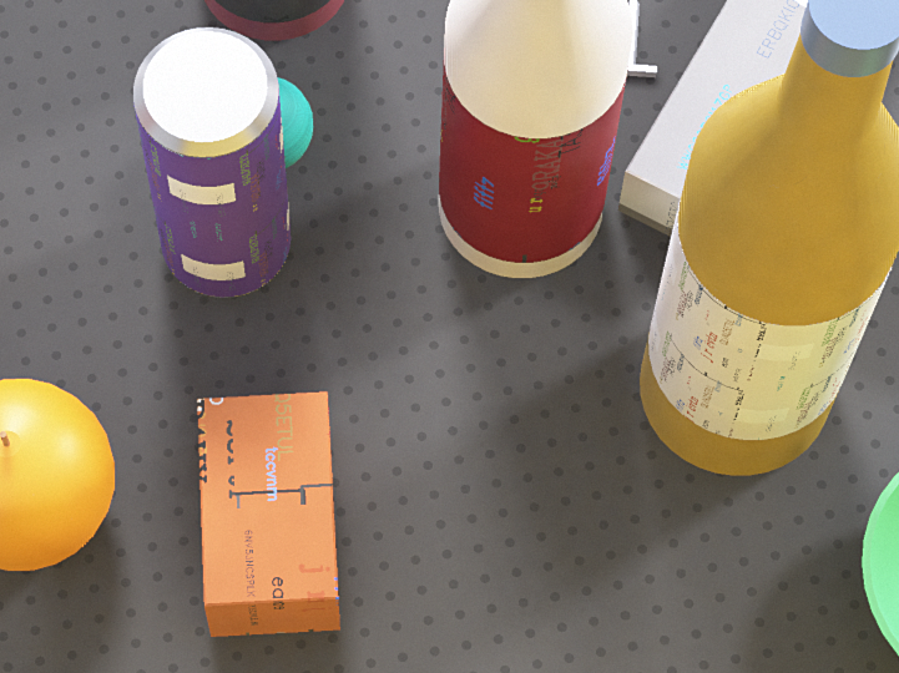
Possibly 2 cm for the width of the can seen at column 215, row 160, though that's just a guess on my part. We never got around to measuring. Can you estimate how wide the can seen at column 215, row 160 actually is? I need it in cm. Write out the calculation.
Distance ≈ 98.4 cm
Edges: (147, 175), (283, 149)
Apparent size = √((283 - 147)² + (175 - 149)²) = 138 px
Focal length ≈ 2650 px
Physical size = distance × apparent size / focal length = 98.4 × 138 / 2650 = 5.1 cm
